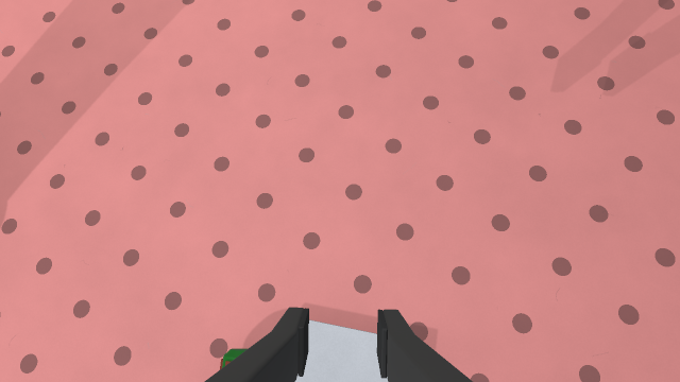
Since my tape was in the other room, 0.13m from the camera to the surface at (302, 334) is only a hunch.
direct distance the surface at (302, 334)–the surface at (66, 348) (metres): 0.2
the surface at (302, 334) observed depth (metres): 0.1
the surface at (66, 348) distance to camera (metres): 0.22
